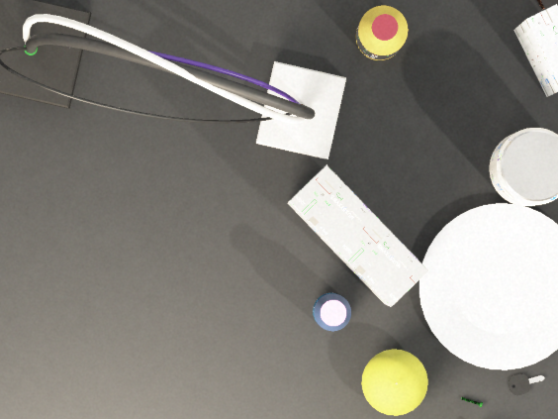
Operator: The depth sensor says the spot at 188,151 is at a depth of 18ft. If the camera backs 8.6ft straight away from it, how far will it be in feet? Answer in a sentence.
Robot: That comes to 26.6ft.
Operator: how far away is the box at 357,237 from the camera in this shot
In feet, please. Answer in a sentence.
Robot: The distance between the lens and the box at 357,237 is 17.1ft.
